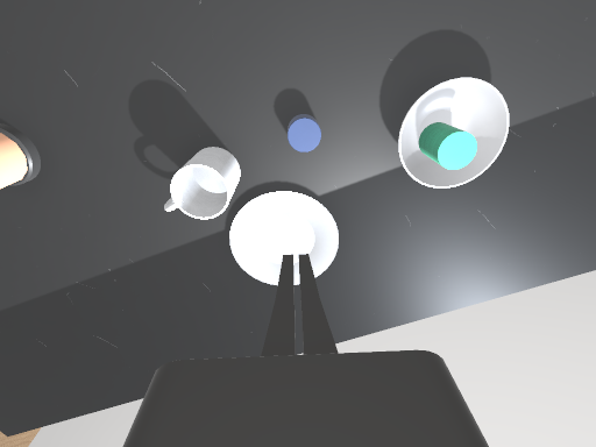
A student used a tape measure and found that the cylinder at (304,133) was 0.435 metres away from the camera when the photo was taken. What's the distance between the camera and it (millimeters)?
Based on your figure, 435 mm.
